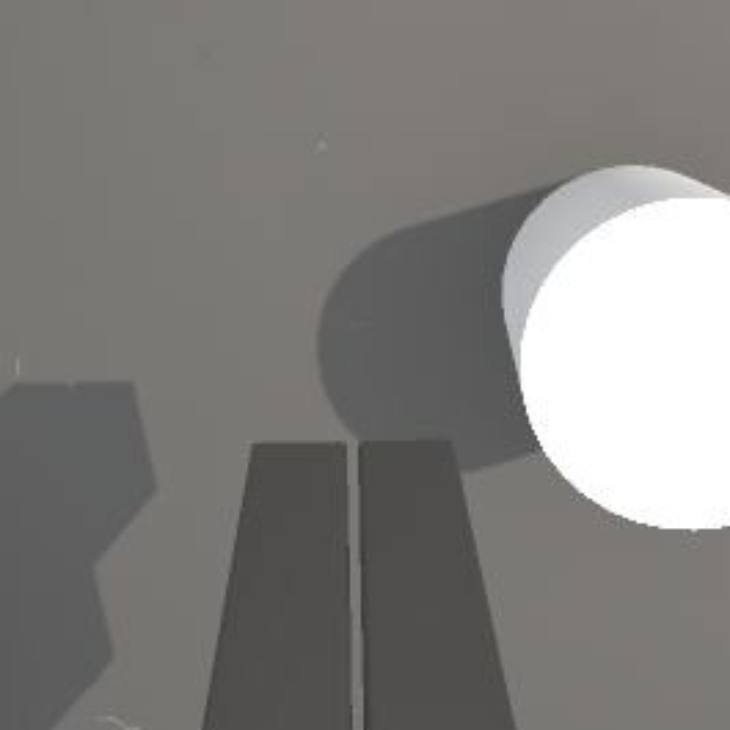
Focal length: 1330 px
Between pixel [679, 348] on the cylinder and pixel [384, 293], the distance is 6.2 centimeters.
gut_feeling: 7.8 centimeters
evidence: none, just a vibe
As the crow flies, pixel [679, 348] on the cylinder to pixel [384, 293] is 6.2 centimeters.
